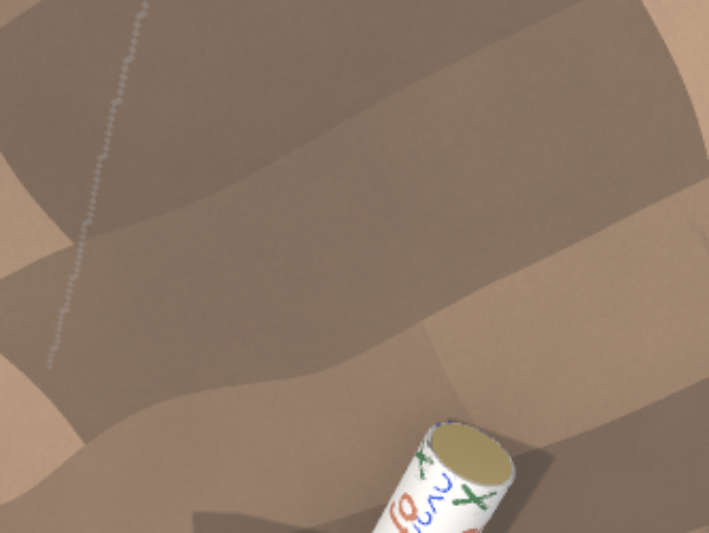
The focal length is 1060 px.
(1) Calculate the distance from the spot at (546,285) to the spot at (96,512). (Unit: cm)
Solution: That's roughly 8cm.
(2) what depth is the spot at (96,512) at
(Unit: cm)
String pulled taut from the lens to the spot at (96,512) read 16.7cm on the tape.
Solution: You said it's 16.7cm.
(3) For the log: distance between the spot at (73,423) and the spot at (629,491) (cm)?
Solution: I get 8.7cm.
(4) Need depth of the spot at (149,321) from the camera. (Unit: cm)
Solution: The depth is 15cm.
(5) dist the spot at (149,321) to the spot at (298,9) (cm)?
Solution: 4.9cm
